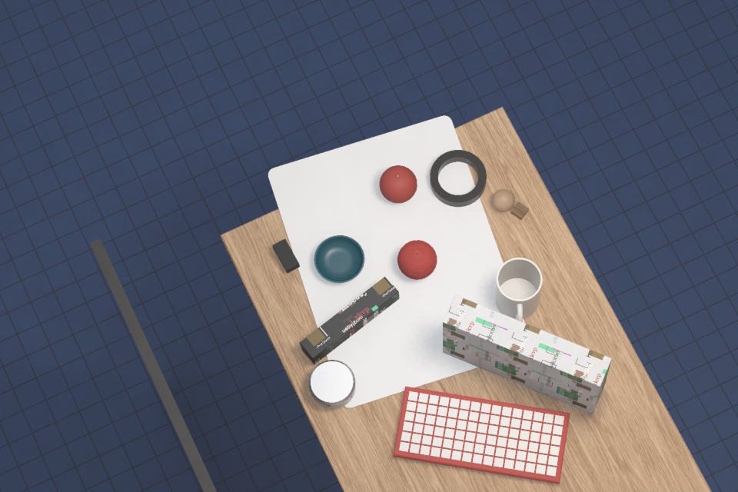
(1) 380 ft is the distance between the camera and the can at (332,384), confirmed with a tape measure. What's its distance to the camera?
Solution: It looks closer to 12.5 ft, so I'd double-check that 380 ft.
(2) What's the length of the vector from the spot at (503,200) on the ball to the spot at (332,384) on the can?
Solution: 1.5 ft
